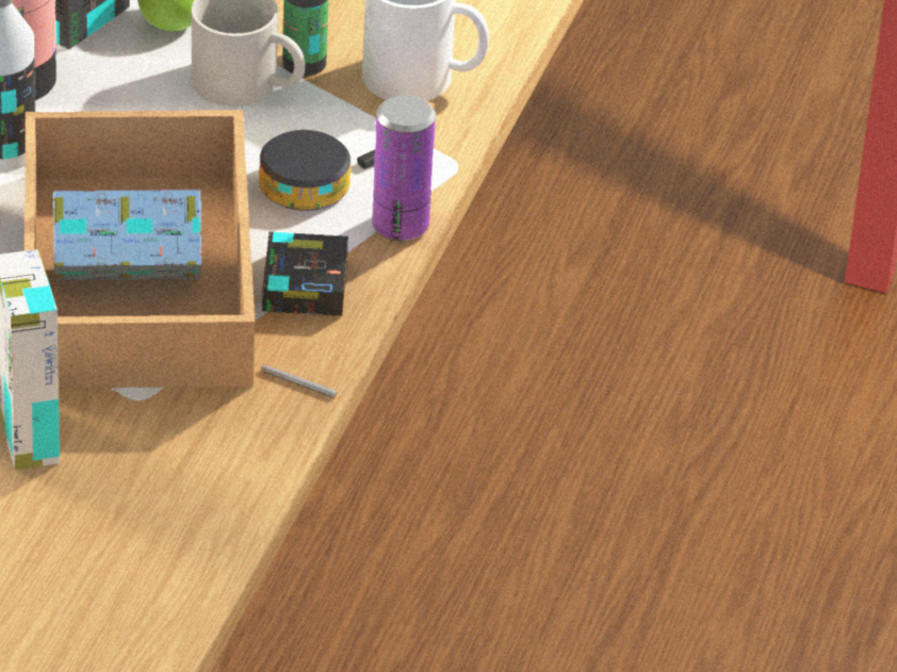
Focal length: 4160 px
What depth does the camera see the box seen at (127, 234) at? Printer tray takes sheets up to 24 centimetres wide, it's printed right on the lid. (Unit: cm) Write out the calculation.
Actual size: about 13.0 cm
Edge pixels: (53, 235), (200, 234)
Size in pixels = sqrt((200 - 53)^2 + (235 - 234)^2) = 147 px
Depth = focal length * actual size / size in pixels = 4160 * 13.0 / 147 = 367.9 cm
